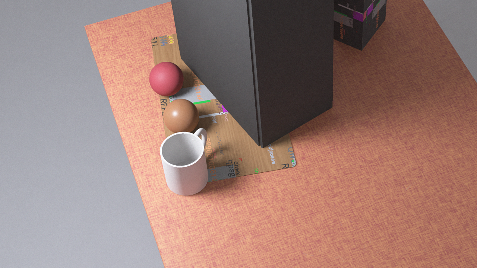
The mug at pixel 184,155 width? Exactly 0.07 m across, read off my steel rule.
Measured across, the mug at pixel 184,155 comes to 0.07 m.

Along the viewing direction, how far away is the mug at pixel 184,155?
The scene depth at the mug at pixel 184,155 is 1.68 m.

